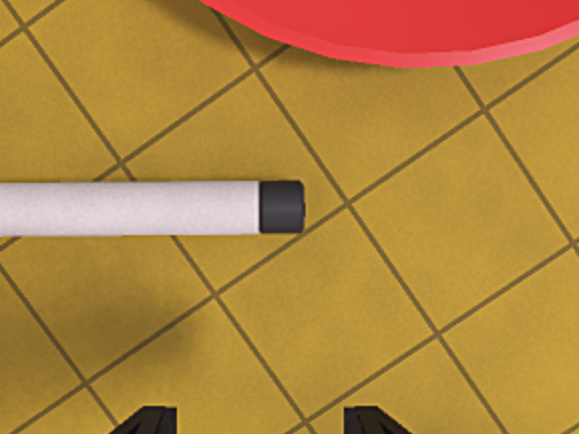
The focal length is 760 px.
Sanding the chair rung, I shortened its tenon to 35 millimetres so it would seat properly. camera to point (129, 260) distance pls 191 millimetres.
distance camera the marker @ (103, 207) 176 millimetres.
